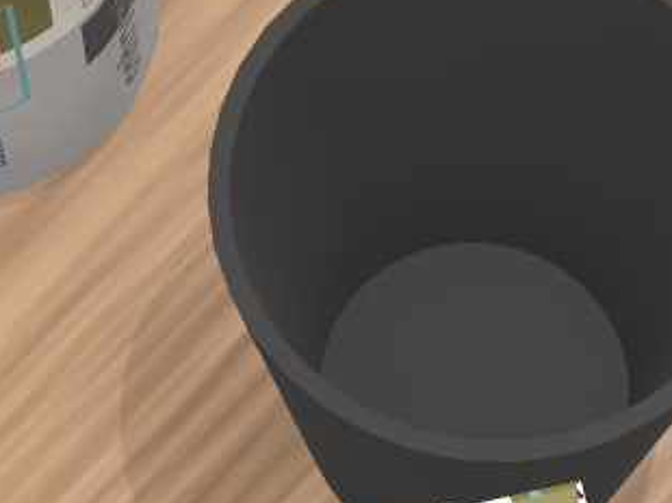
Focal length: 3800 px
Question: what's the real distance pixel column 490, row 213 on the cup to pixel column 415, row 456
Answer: 10 cm.

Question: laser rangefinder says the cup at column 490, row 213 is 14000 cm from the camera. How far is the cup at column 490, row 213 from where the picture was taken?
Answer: That 14000 cm doesn't fit this picture. I'd estimate 61.2 cm.

